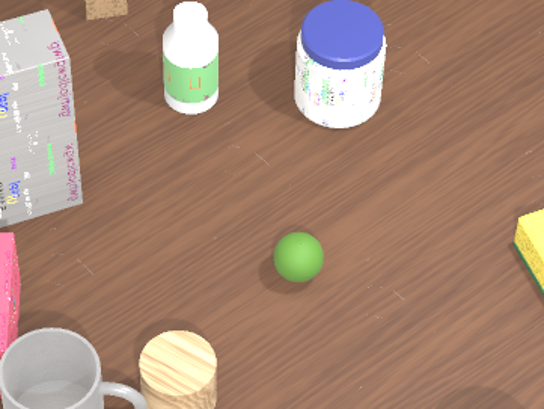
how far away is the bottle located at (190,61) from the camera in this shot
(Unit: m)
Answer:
1.72 m
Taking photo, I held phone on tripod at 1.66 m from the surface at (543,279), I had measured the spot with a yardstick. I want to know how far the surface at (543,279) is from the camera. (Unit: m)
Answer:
1.66 m
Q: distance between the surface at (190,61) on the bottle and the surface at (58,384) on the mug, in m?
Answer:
0.32 m
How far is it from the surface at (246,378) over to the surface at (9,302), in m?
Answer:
0.21 m
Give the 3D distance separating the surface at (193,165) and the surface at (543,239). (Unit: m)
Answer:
0.32 m
